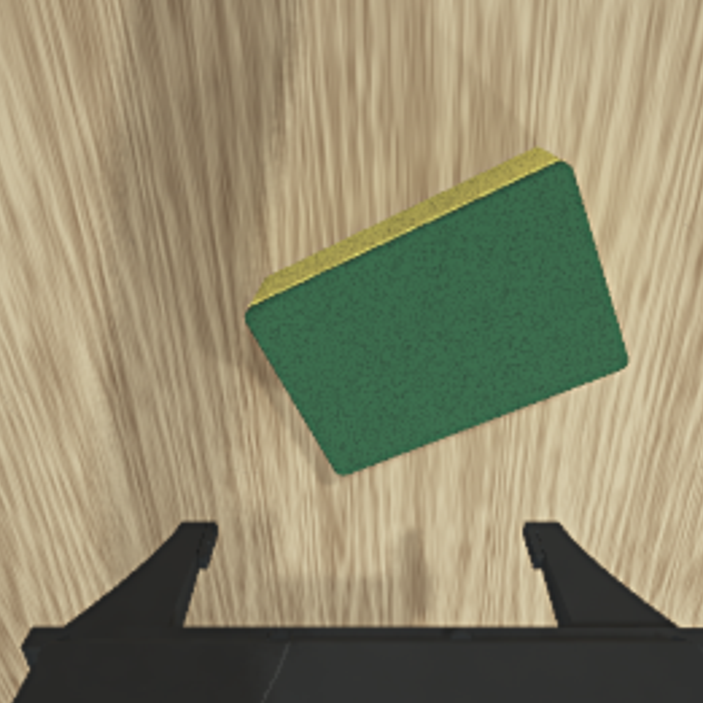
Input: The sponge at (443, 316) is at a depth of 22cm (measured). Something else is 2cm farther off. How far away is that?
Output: That would be 24cm.
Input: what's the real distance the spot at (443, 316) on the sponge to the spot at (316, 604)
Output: Straight line: 19cm.
